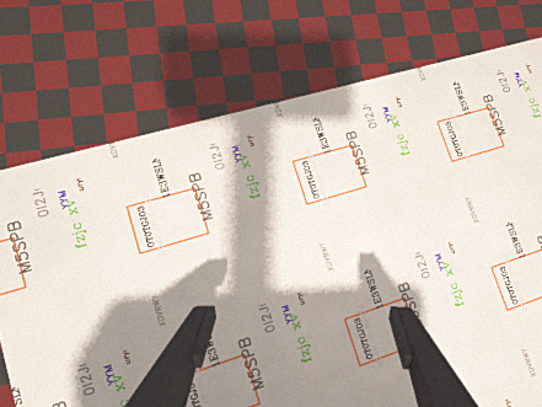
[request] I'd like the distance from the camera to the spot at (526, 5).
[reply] 0.202 m.
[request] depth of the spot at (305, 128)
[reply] 0.181 m.
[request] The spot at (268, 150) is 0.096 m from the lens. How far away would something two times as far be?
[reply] 0.192 m.
